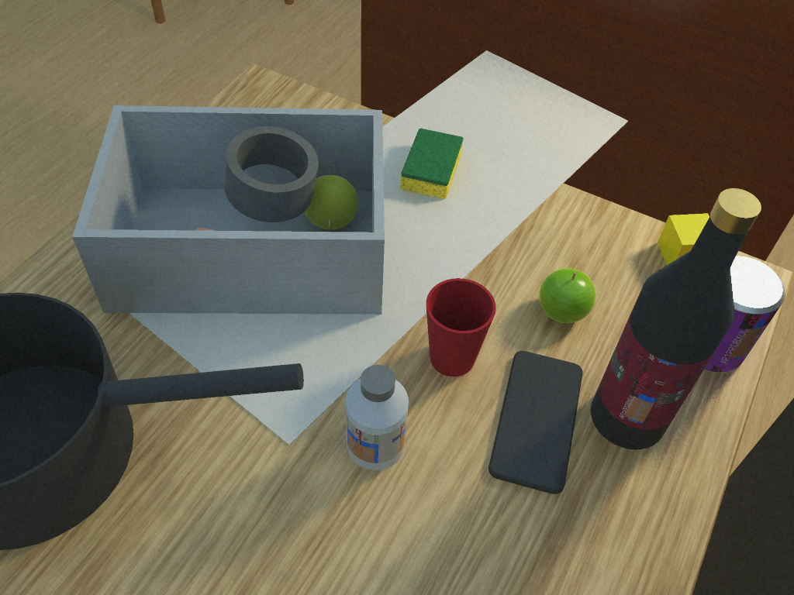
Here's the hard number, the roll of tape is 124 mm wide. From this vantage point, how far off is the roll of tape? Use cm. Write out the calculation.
True size ≈ 12.4 cm (given)
Edges: (225, 166), (315, 181)
Size in the image = √((315 - 225)² + (181 - 166)²) = 91 px
Focal length ≈ 800 px
Distance = focal length × true size / size in the image = 800 × 12.4 / 91 = 109.0 cm
